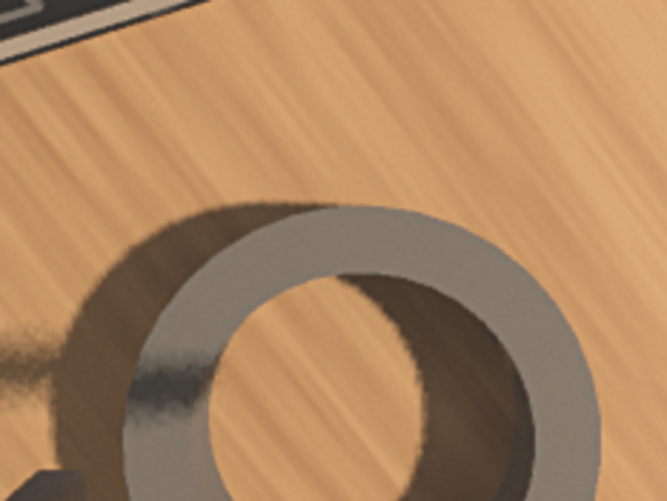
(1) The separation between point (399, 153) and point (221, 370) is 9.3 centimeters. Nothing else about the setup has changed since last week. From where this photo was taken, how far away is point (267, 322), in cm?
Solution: 29.6 centimeters.
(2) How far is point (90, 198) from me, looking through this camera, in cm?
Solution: 29.6 centimeters.
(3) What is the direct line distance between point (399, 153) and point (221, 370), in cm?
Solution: 9.3 centimeters.
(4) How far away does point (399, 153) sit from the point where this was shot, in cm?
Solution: 29.1 centimeters.
